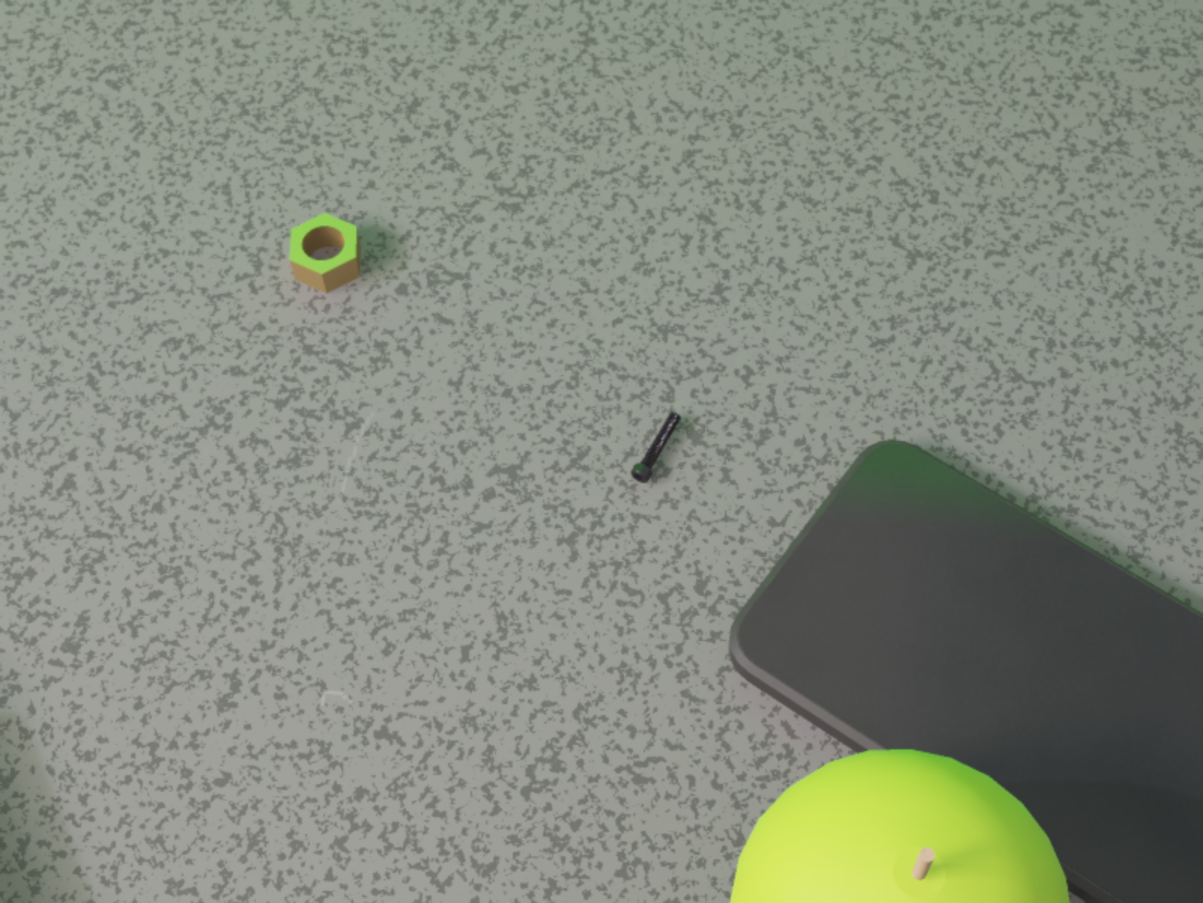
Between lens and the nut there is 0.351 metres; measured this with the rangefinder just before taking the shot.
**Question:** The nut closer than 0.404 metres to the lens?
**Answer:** yes

